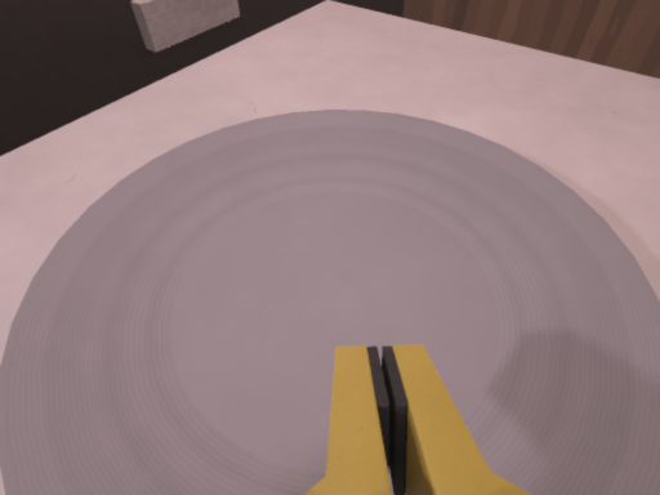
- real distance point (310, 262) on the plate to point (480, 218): 8.9 centimetres
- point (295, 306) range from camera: 18 centimetres
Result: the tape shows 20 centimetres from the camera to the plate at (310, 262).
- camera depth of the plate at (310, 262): 20 centimetres
